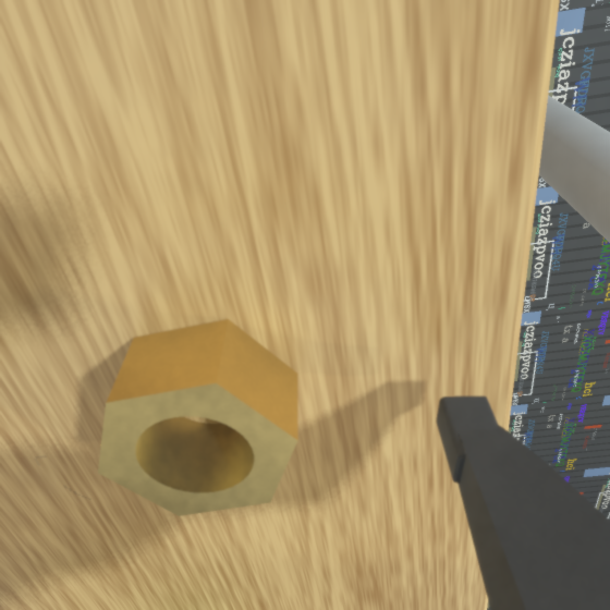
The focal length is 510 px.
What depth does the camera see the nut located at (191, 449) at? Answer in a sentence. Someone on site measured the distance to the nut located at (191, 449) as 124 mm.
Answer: That's 124 mm.
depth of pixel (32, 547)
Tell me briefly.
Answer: 164 mm from the camera.
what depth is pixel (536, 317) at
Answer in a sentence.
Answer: The depth is 1237 mm.
